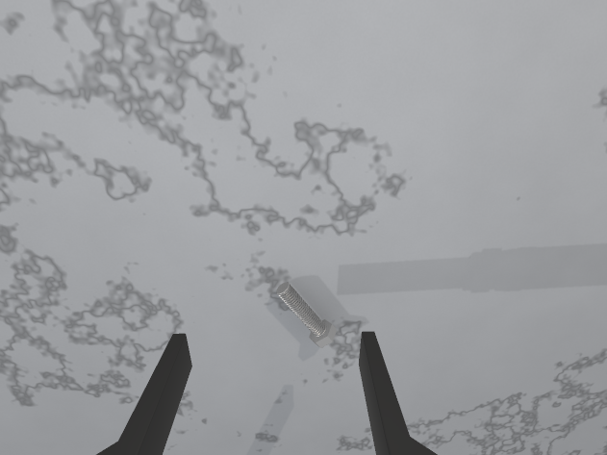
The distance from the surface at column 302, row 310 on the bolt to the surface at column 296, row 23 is 12 cm.
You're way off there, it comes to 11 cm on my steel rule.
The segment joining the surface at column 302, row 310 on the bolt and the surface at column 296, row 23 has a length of 11 cm.
